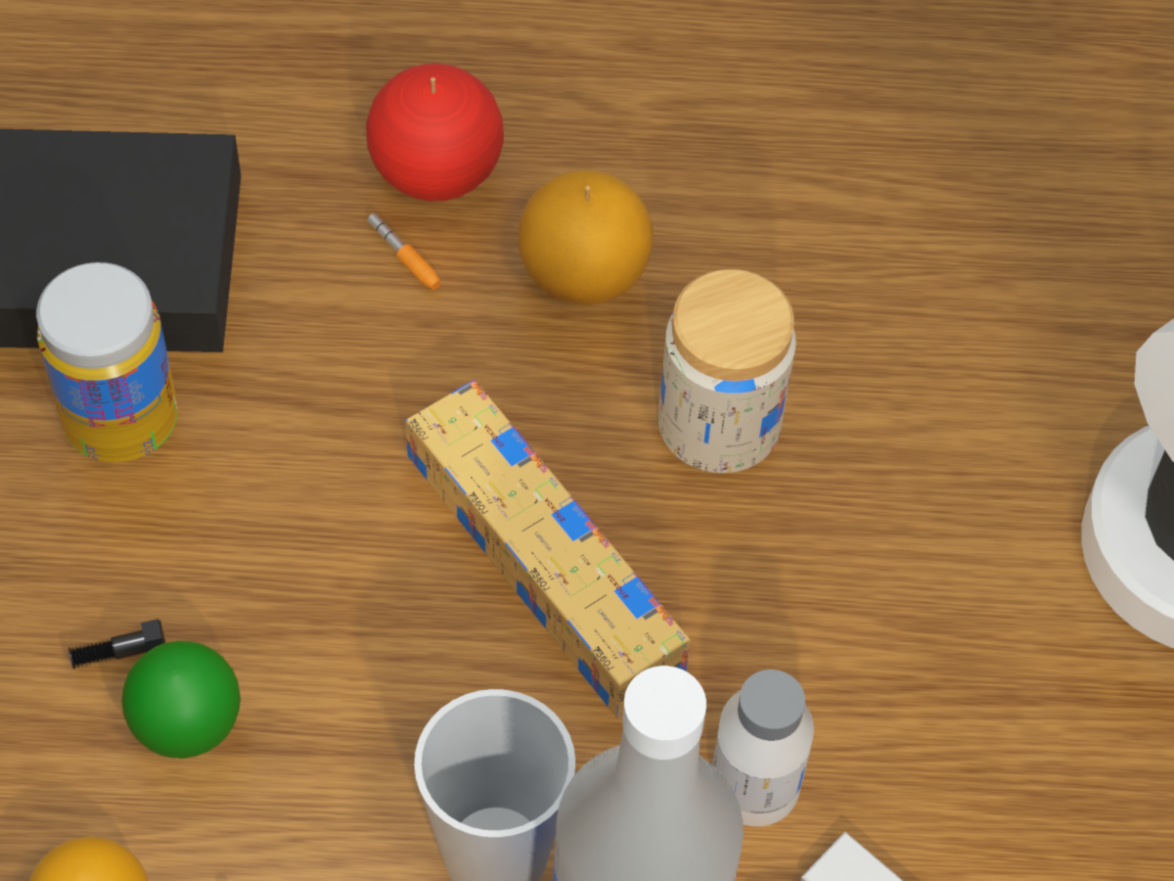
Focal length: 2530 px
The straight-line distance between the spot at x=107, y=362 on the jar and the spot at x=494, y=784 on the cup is 281 mm.
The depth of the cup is 1205 mm.
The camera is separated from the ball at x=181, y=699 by 1194 mm.
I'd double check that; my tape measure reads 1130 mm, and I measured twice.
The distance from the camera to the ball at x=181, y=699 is 1130 mm.
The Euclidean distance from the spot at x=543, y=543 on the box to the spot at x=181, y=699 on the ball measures 186 mm.
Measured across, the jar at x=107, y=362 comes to 57 mm.
